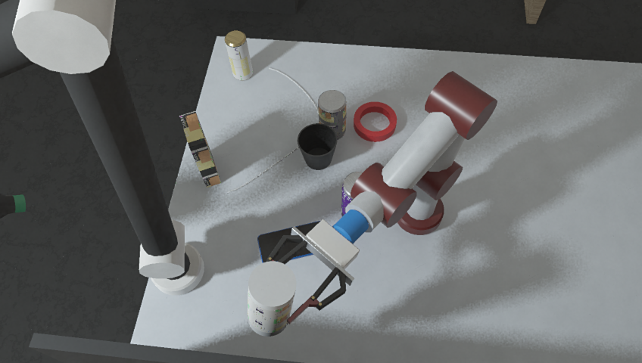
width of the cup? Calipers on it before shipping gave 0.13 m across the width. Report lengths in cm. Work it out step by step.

Actual size ≈ 13.0 cm, as given
So the width is 13.0 cm.
